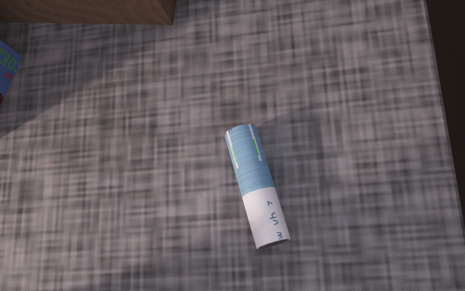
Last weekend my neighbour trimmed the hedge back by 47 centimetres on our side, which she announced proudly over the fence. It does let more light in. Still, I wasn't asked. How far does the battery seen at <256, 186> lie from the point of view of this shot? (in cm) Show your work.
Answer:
Real span ≈ 6.6 cm
Opposite edges: (237, 125), (274, 245)
Span in pixels = √((274 - 237)² + (245 - 125)²) = 126 px
Focal length ≈ 490 px
Distance from the camera = focal length · real span / span in pixels = 490 · 6.6 / 126 = 25.7 cm
